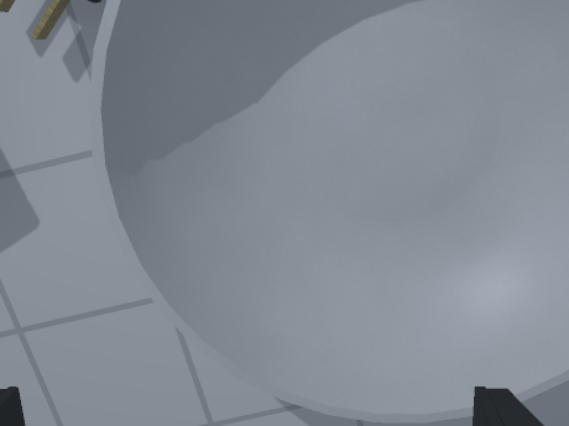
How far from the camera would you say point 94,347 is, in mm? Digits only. 202
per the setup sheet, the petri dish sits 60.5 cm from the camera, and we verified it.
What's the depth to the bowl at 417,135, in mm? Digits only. 171
